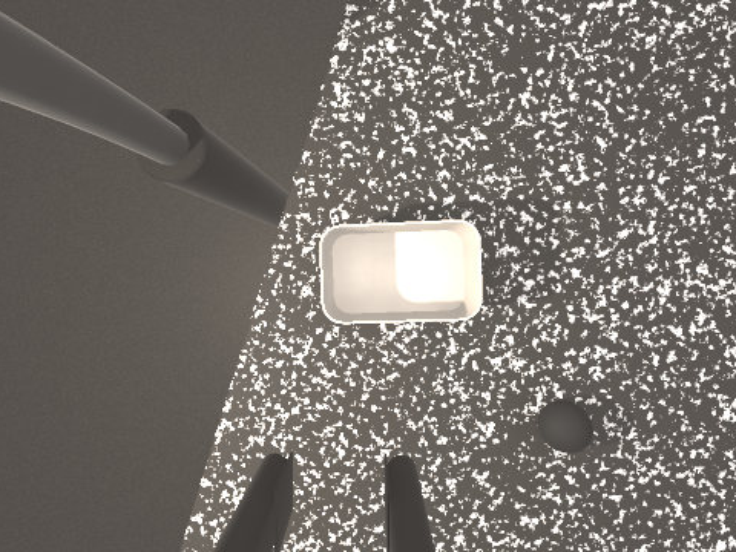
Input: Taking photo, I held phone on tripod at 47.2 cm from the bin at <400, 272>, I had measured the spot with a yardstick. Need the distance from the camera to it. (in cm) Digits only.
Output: 47.2
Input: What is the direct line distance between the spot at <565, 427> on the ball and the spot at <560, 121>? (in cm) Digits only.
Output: 33.1
